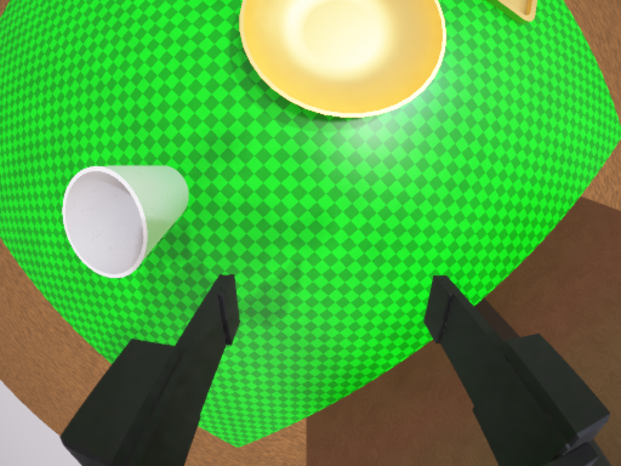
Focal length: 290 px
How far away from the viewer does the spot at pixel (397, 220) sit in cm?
approximately 26.9 cm

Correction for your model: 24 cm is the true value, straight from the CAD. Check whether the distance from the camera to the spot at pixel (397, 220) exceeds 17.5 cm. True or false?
true

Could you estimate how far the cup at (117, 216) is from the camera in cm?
approximately 19.4 cm

